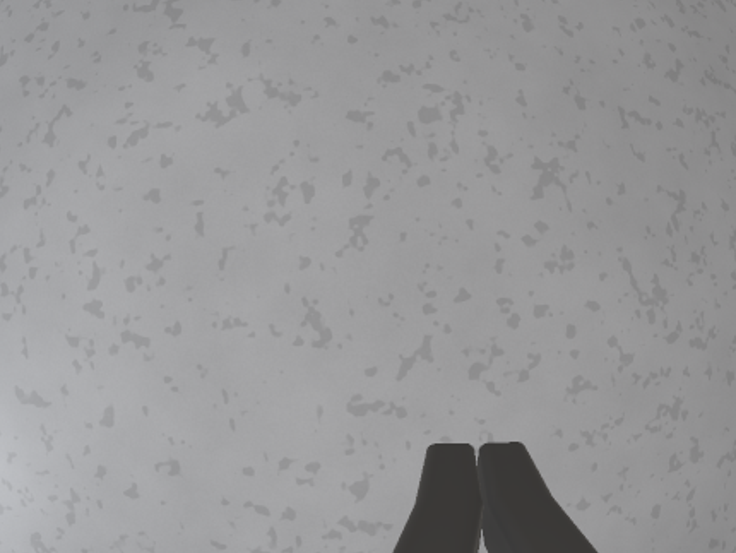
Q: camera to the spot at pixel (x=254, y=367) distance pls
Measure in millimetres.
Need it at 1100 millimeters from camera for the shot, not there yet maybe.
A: Close to 147 millimeters.
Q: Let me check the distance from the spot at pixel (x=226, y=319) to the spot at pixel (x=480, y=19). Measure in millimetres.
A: Close to 138 millimeters.
